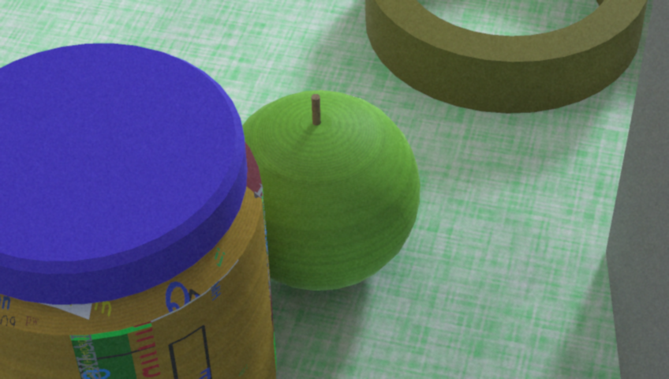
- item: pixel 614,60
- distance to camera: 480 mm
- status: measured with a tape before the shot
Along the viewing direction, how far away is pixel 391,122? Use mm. 410 mm
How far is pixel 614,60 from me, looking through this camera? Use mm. 480 mm
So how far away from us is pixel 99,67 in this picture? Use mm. 349 mm
